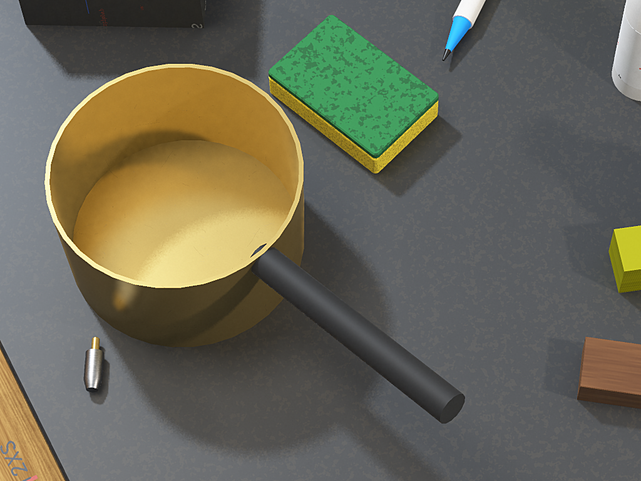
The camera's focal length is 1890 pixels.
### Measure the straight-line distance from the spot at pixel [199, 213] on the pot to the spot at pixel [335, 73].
The distance is about 5.6 in.

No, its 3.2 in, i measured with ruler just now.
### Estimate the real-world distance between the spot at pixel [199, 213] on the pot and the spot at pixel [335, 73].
I'll go with the given 3.2 in.

